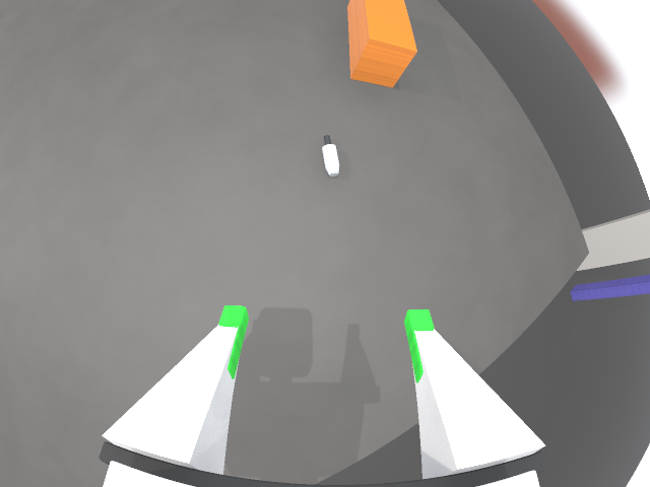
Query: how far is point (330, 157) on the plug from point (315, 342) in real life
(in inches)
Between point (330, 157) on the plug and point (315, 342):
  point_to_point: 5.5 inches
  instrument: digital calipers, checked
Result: 5.5 inches
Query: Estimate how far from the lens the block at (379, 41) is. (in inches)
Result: about 8.2 inches
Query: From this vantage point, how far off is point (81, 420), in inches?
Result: about 6.1 inches
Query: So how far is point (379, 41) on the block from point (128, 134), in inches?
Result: about 8.8 inches
